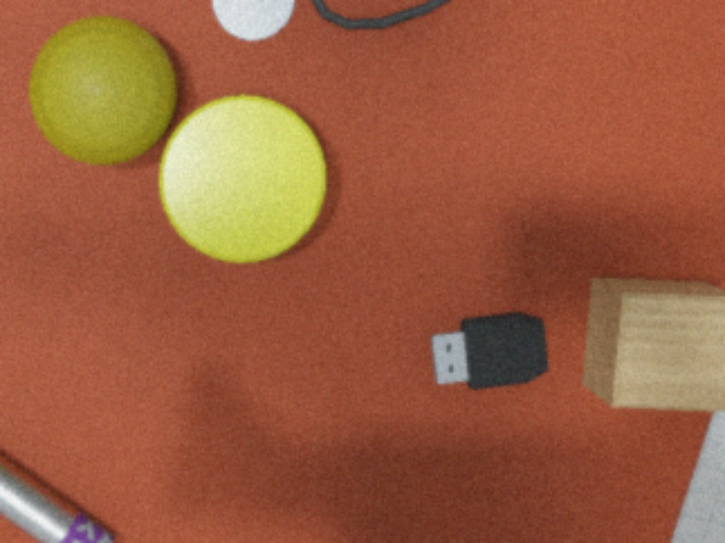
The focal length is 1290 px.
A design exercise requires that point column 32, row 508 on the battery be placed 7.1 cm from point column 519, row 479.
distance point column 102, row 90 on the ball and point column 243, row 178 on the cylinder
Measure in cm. 4.5 cm
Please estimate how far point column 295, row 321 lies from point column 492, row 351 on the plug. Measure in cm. 5.6 cm
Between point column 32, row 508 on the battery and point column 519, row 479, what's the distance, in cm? 14.3 cm
